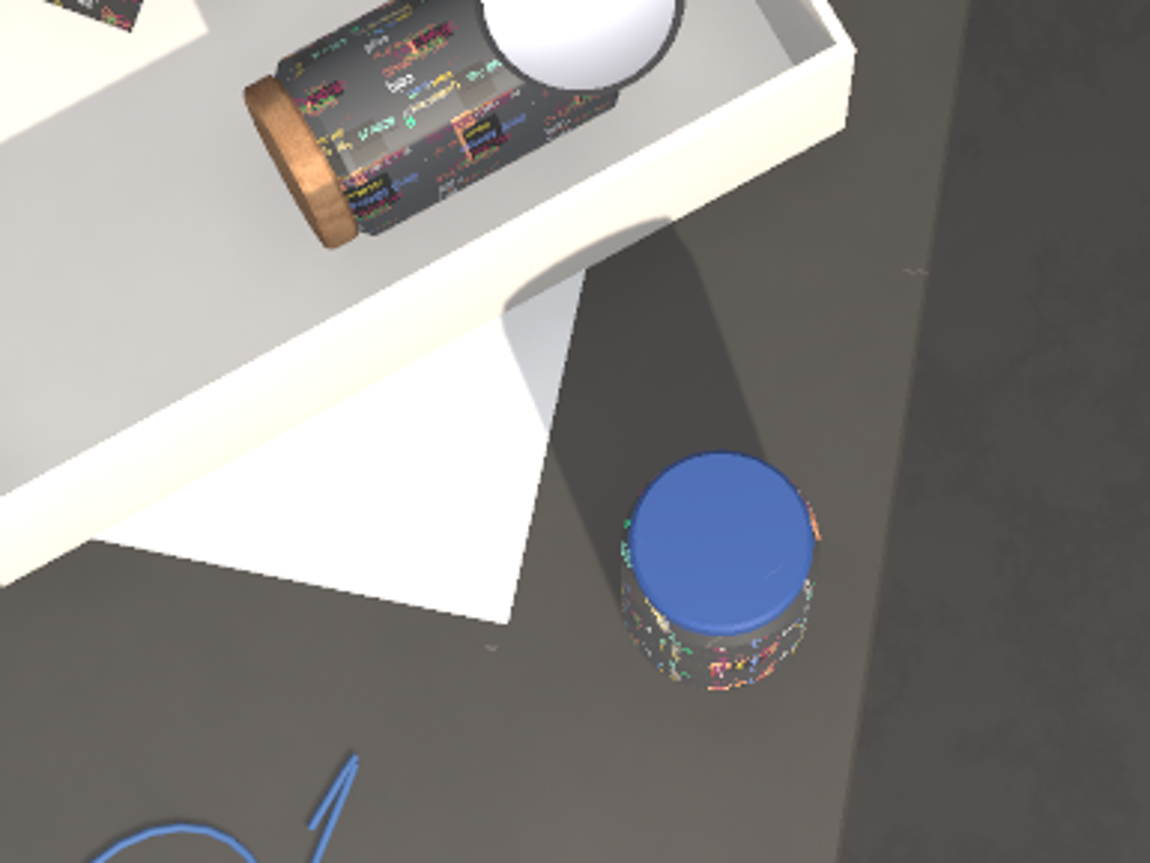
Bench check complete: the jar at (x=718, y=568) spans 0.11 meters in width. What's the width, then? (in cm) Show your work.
Physical span ≈ 11.0 cm (given)
So the width is 11.0 cm.
